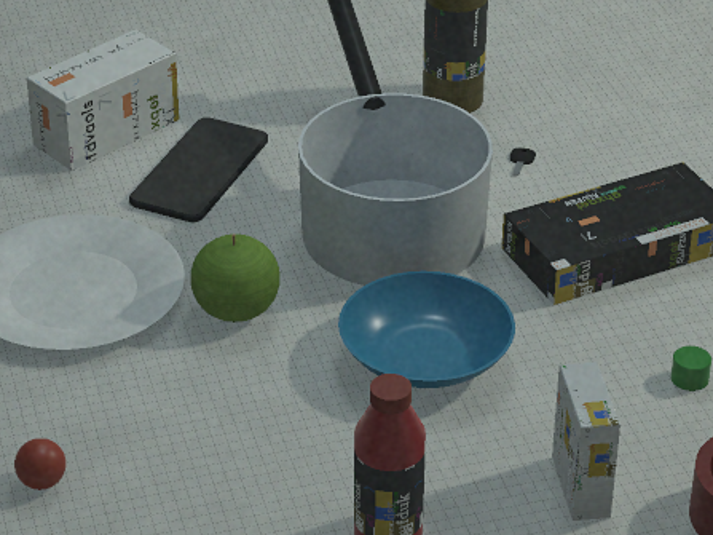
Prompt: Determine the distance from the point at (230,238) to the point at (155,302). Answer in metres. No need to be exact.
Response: About 0.1 m.

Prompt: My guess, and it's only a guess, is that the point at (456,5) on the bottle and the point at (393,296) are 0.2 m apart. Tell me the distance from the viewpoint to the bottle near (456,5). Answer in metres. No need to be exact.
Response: About 2 m.

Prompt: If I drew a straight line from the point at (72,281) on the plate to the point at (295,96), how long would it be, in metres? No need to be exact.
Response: About 0.4 m.

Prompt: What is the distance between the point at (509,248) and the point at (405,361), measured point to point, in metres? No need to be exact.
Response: About 0.2 m.

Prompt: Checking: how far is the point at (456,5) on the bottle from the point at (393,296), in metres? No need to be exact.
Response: About 0.3 m.

